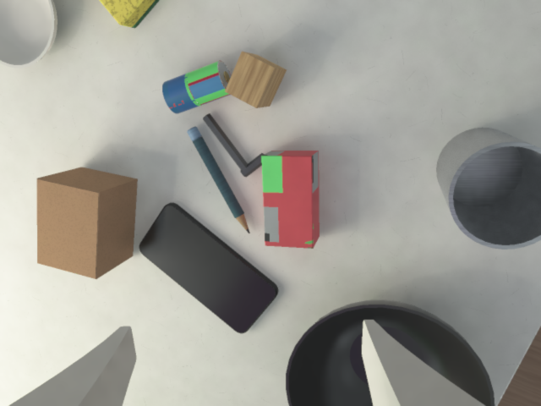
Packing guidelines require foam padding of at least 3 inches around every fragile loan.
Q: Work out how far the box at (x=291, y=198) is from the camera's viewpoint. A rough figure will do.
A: 17 inches.
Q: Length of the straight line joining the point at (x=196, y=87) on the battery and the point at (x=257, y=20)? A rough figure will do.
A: 3 inches.
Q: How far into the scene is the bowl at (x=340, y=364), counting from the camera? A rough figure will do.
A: 19 inches.
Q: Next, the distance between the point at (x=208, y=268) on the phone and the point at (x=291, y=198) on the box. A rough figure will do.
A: 5 inches.
